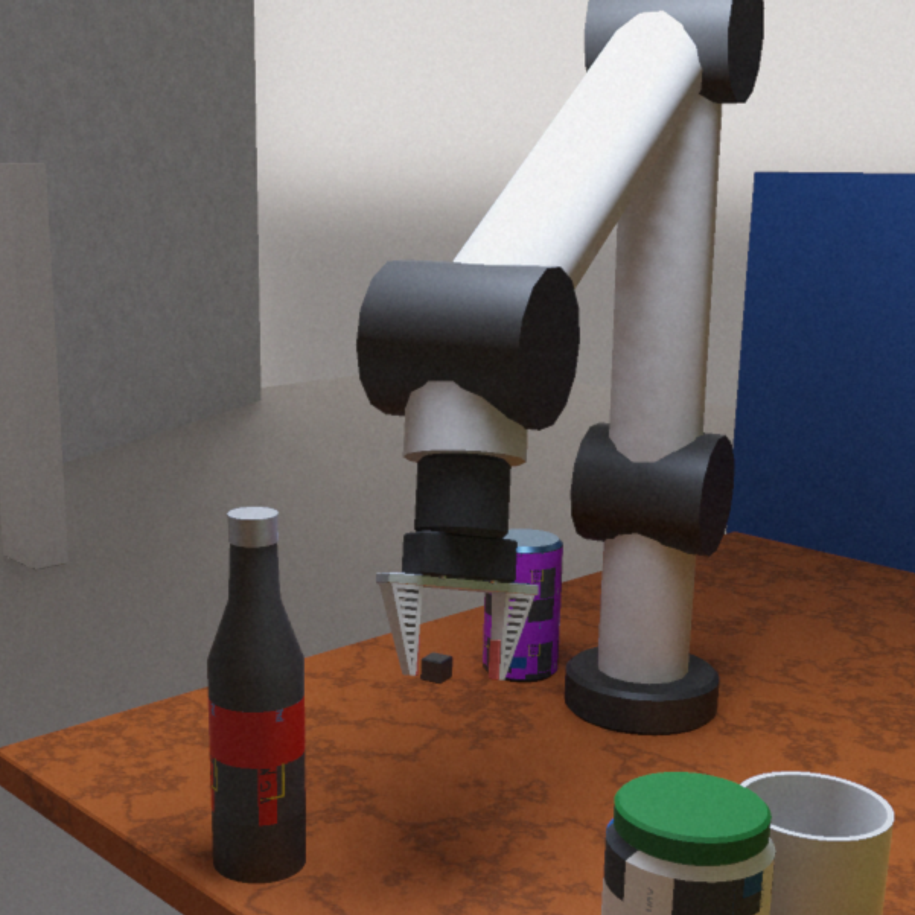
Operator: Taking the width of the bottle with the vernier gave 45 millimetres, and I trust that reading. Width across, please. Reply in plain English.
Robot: The bottle has a width of 45 millimetres.
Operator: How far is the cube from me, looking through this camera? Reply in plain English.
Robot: The distance between the lens and the cube is 915 millimetres.
